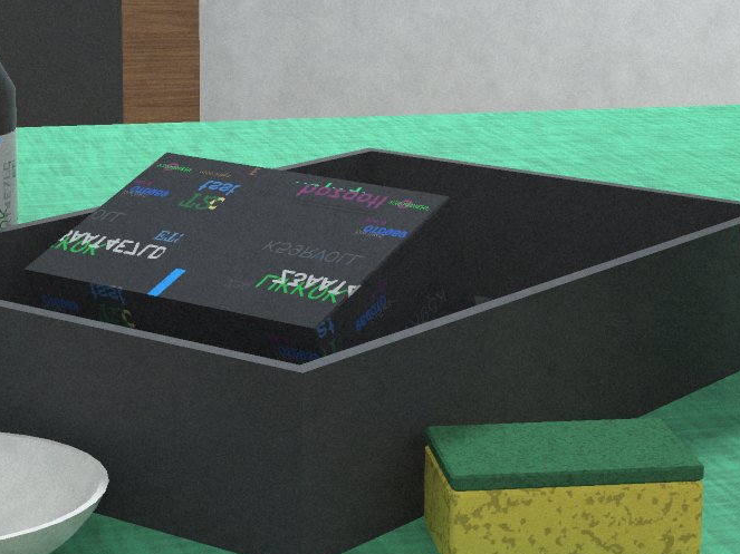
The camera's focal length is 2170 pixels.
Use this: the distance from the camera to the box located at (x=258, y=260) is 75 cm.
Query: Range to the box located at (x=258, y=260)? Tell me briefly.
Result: According to the information above, 75 cm.
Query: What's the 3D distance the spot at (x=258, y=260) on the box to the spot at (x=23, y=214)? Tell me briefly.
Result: Straight line: 41 cm.
